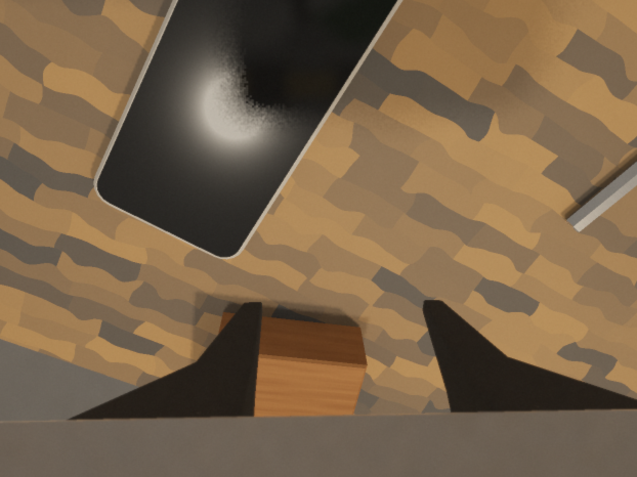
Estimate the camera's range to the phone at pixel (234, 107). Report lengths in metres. 0.206
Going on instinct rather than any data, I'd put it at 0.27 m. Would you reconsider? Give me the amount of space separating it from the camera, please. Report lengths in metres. 0.206
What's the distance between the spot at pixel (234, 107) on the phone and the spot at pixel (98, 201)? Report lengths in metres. 0.085
